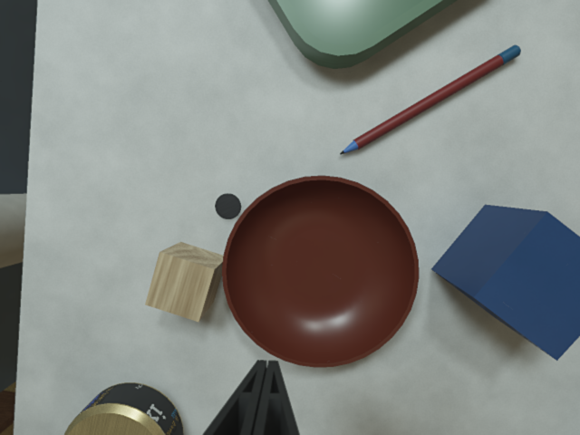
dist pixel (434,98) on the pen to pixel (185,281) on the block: 218 millimeters
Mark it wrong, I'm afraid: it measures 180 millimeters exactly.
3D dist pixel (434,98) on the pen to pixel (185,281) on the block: 180 millimeters
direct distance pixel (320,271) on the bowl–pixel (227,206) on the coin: 73 millimeters
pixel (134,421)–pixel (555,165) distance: 302 millimeters
